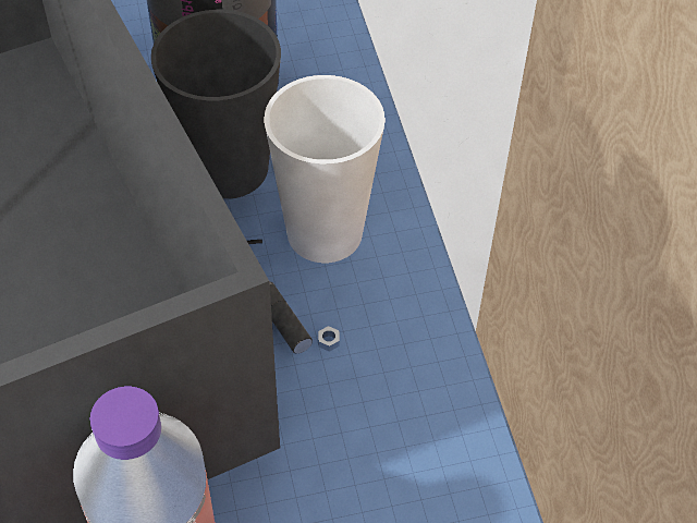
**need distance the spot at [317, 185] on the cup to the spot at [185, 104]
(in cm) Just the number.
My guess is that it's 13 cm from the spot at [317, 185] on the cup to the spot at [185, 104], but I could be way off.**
9.8

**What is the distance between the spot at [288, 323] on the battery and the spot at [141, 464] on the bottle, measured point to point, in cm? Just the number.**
21.7

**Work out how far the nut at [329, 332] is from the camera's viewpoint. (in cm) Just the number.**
74.8

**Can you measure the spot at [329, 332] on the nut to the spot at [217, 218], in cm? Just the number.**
18

